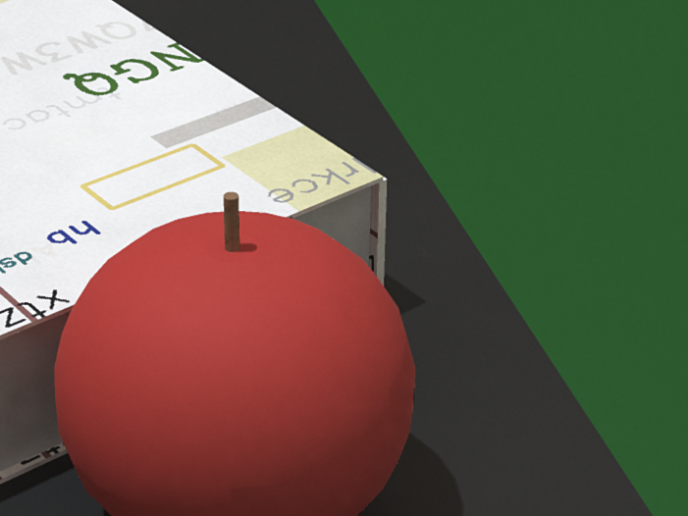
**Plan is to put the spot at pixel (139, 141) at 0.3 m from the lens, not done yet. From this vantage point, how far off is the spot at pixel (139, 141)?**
Around 0.382 m.

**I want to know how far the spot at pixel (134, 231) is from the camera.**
Around 0.354 m.

